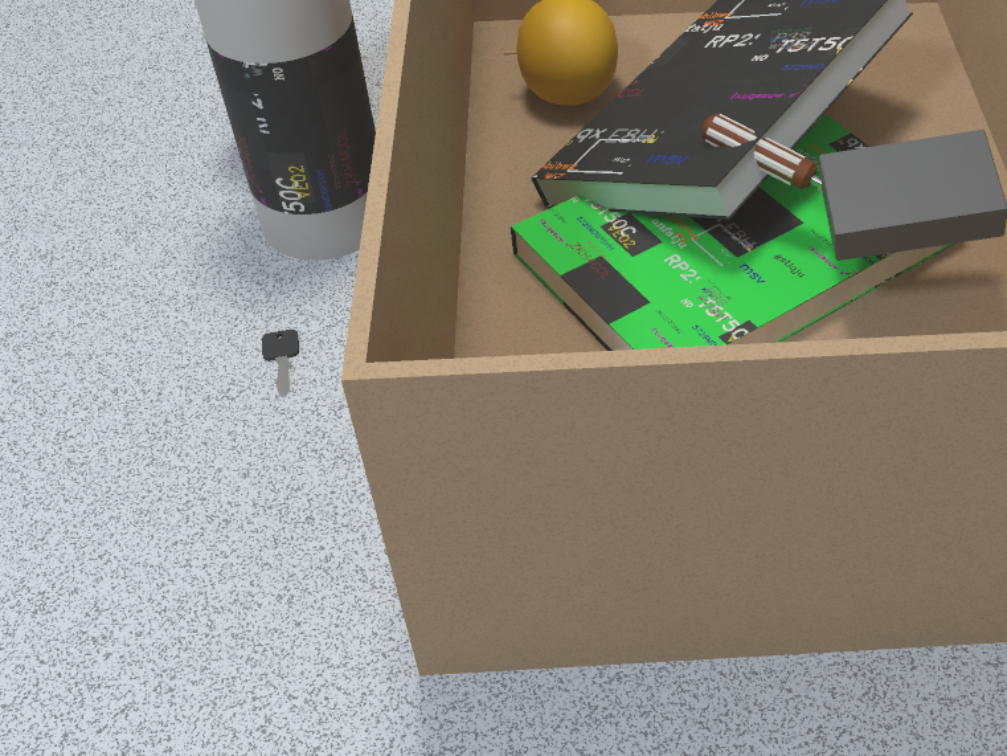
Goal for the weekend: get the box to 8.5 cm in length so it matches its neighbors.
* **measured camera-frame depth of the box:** 74.2 cm
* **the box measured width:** 6.6 cm
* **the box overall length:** 10.1 cm
